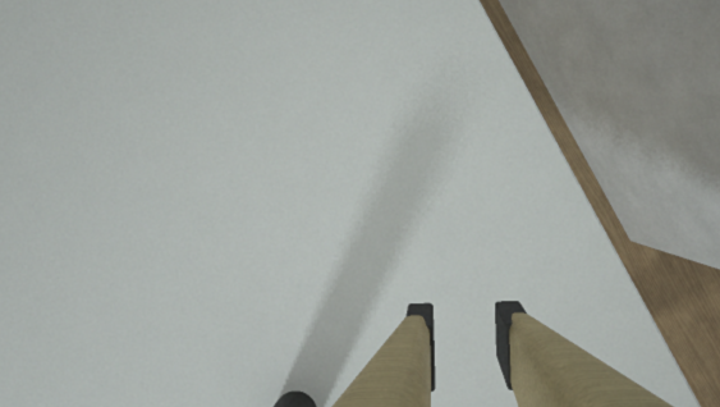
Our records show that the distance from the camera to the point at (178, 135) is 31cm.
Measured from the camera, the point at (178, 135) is 31cm away.
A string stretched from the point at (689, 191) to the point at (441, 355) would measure 56.6cm.
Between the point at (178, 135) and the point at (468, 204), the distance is 21.5cm.
